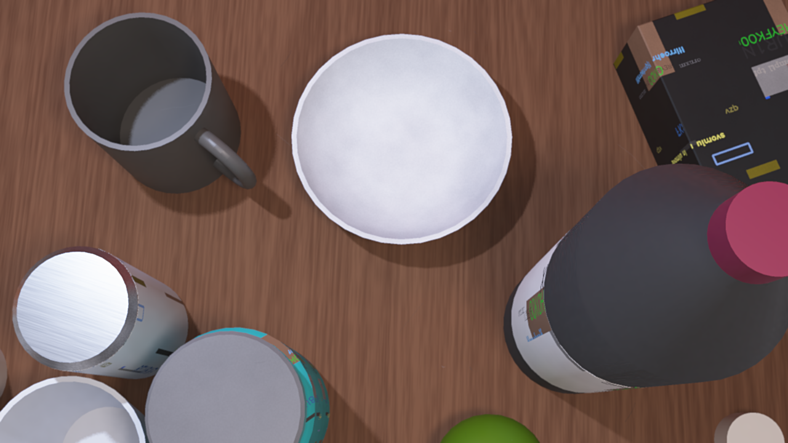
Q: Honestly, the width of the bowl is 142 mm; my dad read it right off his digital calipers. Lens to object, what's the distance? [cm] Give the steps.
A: Actual size ~ 14.2 cm (your figure)
Edge pixels: (293, 147), (510, 130)
Apparent size = sqrt((510 - 293)**2 + (147 - 130)**2) = 218 px
Focal length ~ 850 px
Distance from the camera = focal length * actual size / apparent size = 850 * 14.2 / 218 = 55.4 cm
